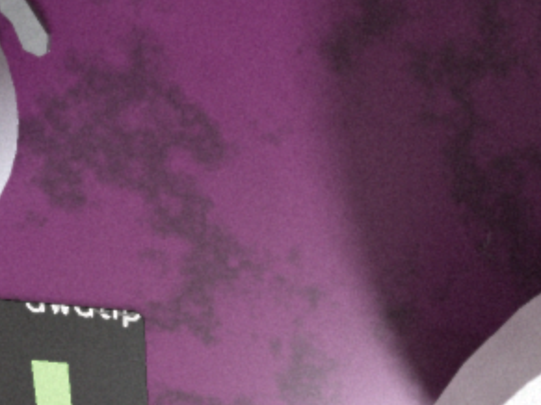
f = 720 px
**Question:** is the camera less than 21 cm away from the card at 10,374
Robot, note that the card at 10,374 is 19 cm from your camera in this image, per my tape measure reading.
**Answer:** yes

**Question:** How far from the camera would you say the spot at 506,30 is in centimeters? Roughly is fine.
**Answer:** 14 cm

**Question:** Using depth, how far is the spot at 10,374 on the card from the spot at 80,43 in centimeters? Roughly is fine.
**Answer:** 9 cm

